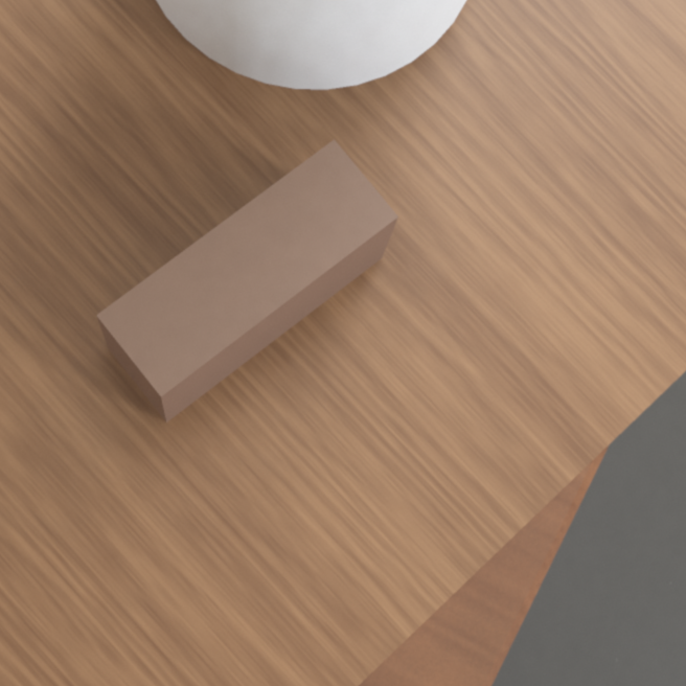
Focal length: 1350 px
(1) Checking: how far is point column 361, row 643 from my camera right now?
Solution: ~265 mm.
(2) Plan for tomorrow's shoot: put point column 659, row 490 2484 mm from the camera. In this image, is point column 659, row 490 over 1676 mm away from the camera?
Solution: No.
